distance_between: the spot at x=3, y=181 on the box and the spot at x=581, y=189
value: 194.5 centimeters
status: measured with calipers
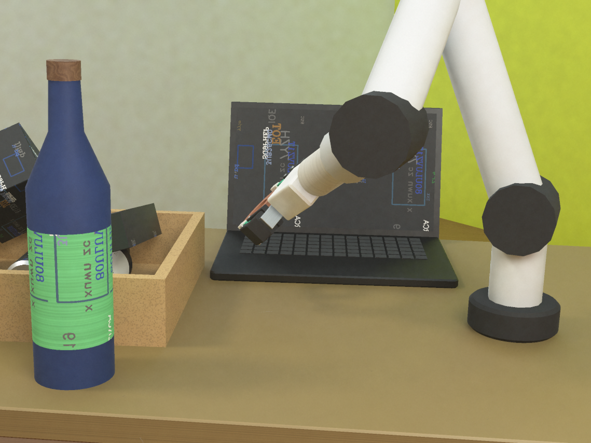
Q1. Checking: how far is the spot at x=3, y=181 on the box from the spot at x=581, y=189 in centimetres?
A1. 194.5

